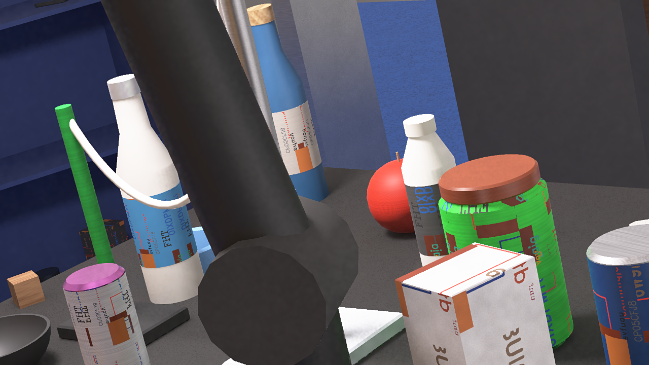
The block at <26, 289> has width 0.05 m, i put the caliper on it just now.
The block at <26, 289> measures 0.05 m across.
